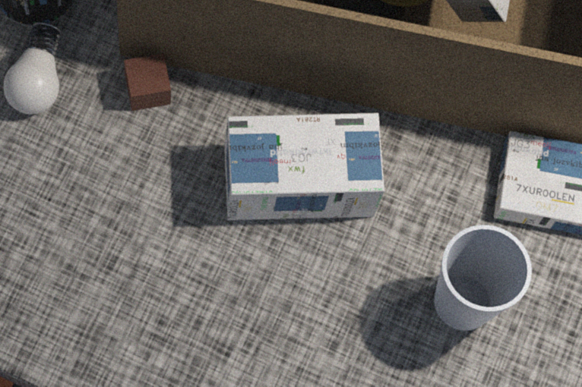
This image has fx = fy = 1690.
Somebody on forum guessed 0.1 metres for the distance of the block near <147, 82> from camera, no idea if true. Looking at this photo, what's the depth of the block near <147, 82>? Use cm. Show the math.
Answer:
Physical size ≈ 3.5 cm
Opposite edges: (127, 85), (168, 78)
Size in the image = sqrt((168 - 127)^2 + (85 - 78)^2) = 42 px
Distance = focal length * physical size / size in the image = 1690 * 3.5 / 42 = 140.8 cm
